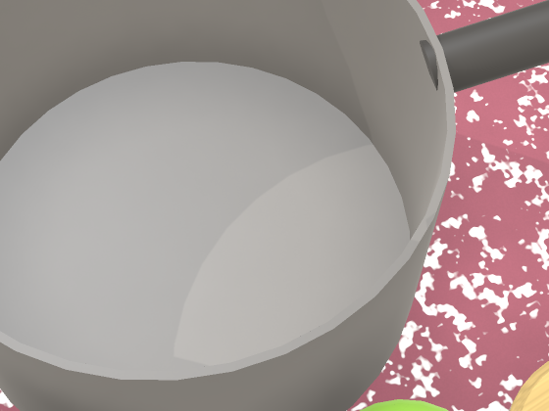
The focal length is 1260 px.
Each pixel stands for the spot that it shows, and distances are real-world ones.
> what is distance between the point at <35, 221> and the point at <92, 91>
2.7 inches
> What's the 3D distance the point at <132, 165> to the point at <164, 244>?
1.6 inches
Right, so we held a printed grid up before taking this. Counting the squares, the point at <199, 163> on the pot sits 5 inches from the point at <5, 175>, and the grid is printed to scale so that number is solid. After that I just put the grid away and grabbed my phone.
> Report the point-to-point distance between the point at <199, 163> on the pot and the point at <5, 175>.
5 inches
